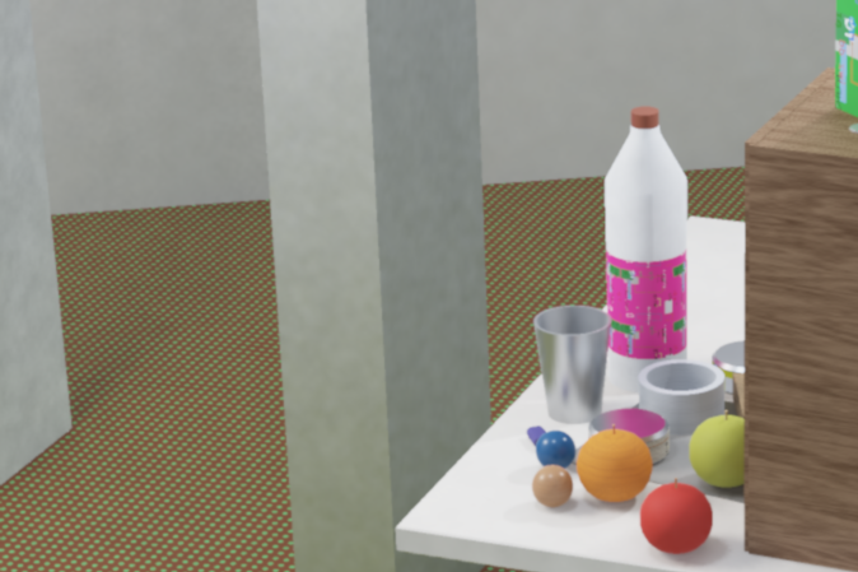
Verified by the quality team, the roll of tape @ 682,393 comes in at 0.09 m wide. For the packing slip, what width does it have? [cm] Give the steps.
True size ≈ 9.0 cm (from the question)
There's nothing to calculate: the width is 9.0 cm.
